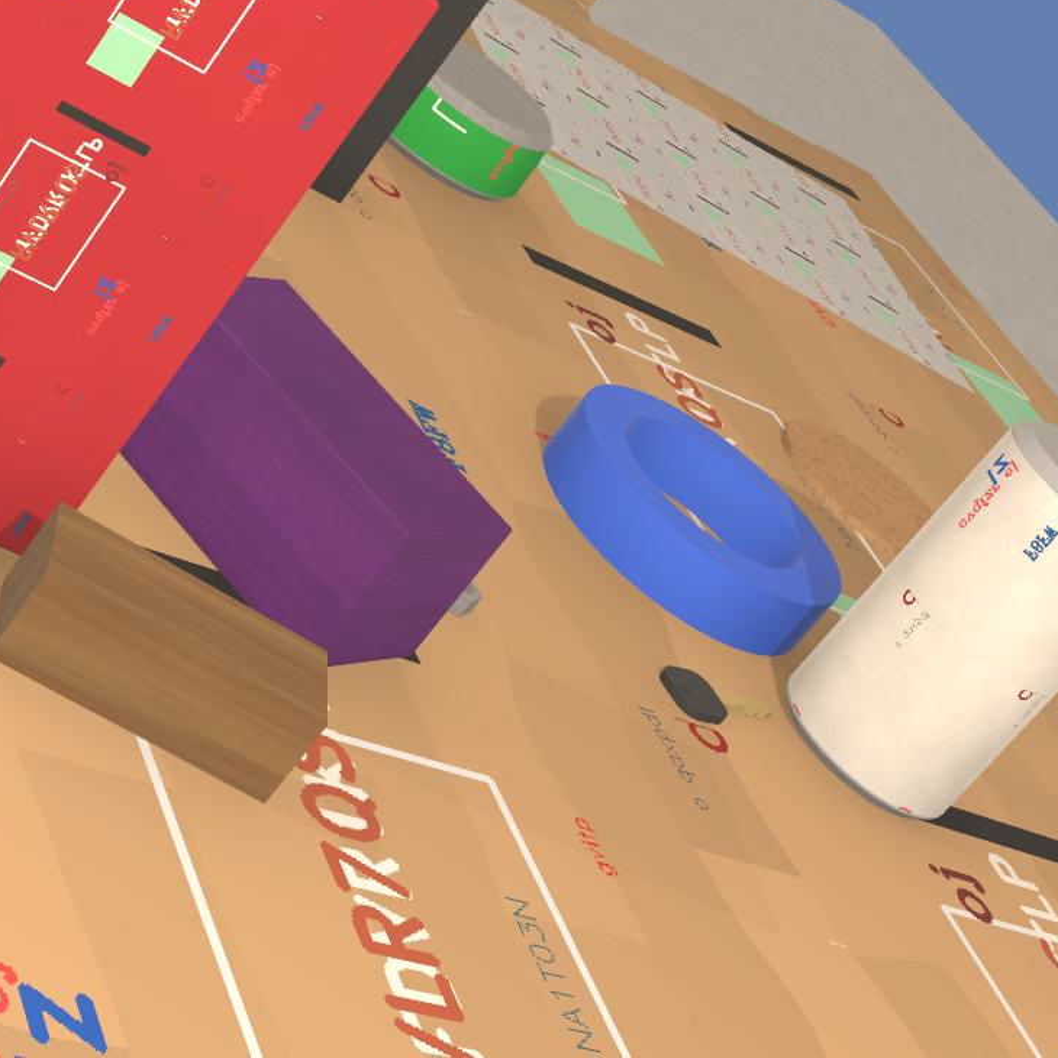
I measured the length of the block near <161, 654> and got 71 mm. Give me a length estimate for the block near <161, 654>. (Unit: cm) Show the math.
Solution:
Real size = 7.1 cm (given)
There's nothing to calculate: the length is 7.1 cm.
